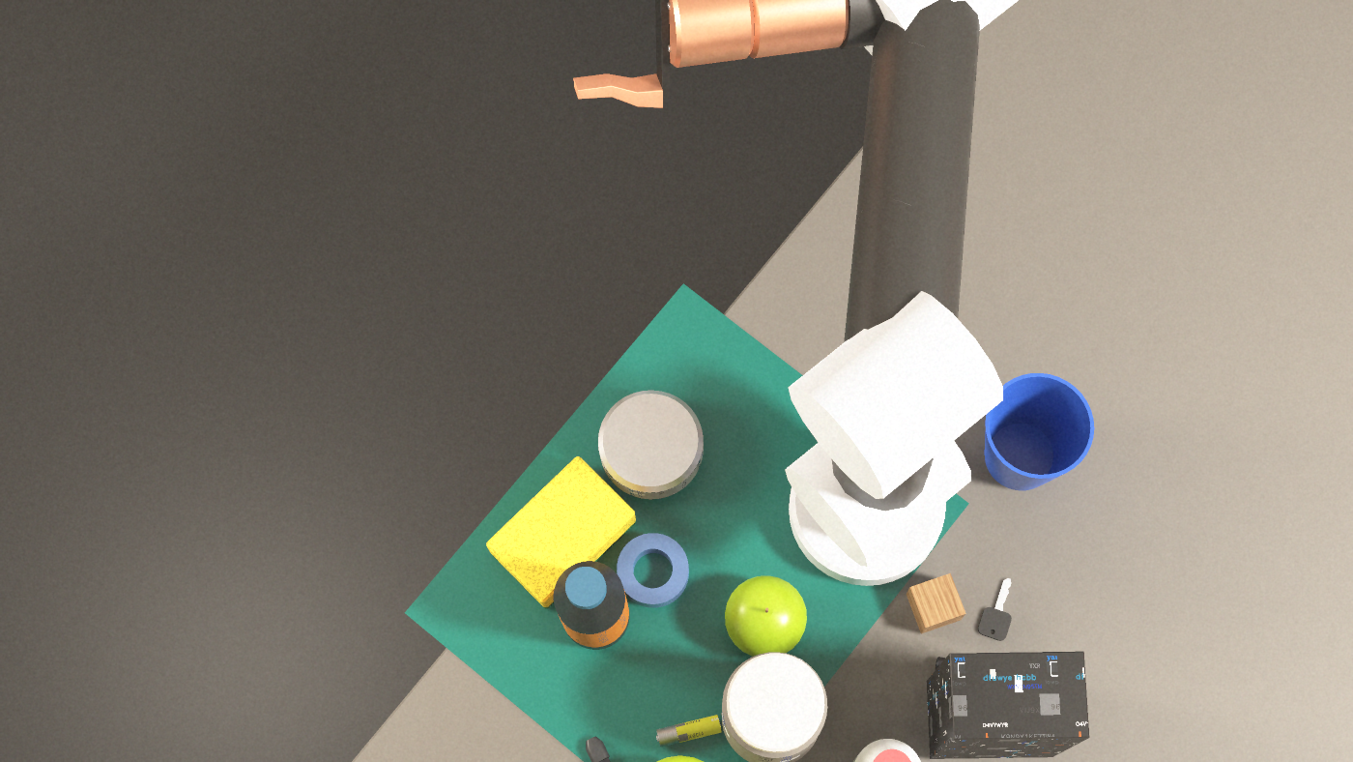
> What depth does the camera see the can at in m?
Estimated at 1.66 m.
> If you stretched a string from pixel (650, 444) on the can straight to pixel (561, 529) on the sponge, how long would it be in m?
roughly 0.1 m
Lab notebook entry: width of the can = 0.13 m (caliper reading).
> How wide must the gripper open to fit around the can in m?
The answer is 0.13 m.
